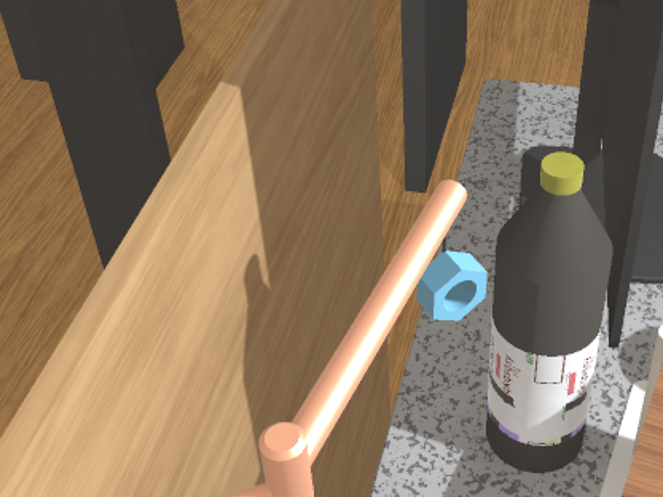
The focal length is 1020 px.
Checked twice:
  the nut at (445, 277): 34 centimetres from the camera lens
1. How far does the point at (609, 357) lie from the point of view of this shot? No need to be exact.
Approx. 82 centimetres
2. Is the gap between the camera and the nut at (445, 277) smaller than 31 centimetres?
Nope
